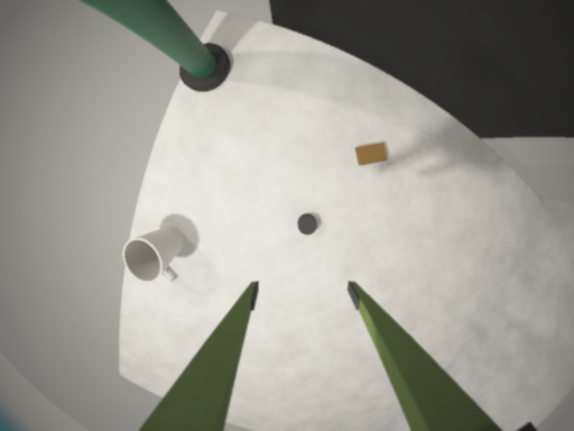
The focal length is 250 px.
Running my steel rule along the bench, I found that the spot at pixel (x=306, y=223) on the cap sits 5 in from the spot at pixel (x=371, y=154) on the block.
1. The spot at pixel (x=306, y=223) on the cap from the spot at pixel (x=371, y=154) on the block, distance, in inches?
5 in
